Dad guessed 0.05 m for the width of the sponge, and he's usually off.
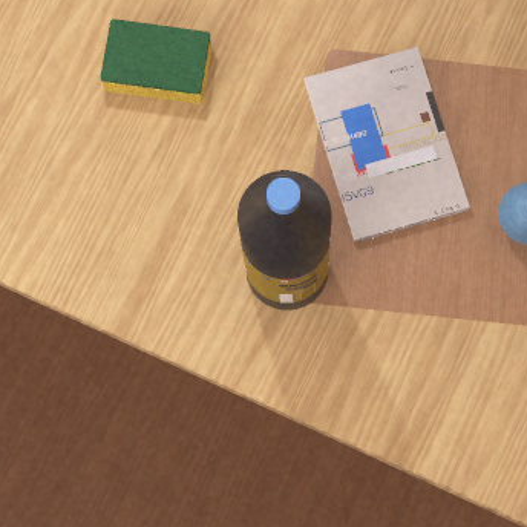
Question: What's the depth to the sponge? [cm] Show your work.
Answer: Physical size ≈ 7.7 cm
Edge pixels: (151, 97), (160, 26)
Size in the image = √((160 − 151)² + (97 − 26)²) = 72 px
Focal length ≈ 1710 px
Distance from the camera = focal length × physical size / size in the image = 1710 × 7.7 / 72 = 182.9 cm
